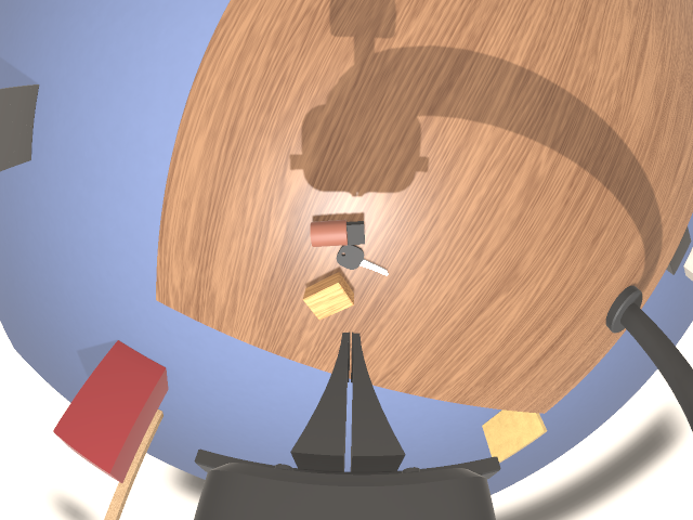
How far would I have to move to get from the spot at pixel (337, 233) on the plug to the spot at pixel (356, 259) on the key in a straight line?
Approximately 4.1 cm.
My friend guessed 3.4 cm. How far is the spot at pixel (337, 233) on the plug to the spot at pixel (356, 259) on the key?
Straight line: 4.1 cm.
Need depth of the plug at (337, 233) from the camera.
I'd estimate 23 cm.
